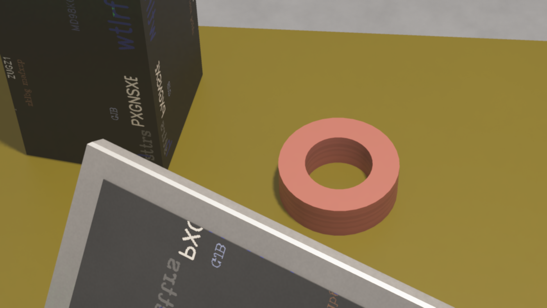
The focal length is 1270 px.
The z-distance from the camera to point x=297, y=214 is 23 inches.
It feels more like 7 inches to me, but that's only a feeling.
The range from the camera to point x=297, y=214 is 23 inches.
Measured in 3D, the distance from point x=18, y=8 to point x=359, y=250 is 7 inches.
